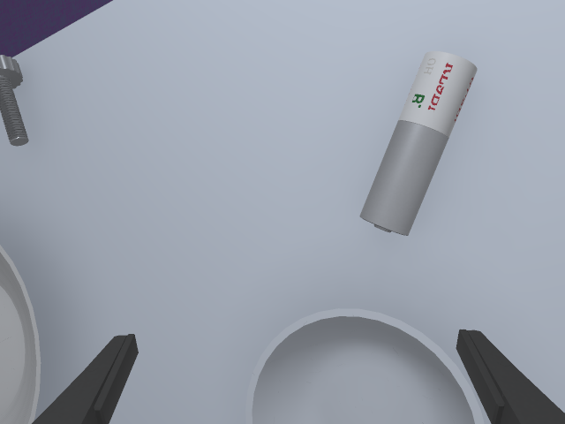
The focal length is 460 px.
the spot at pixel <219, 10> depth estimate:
235 mm
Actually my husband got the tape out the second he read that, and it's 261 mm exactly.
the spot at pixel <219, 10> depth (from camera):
261 mm
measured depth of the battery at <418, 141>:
196 mm
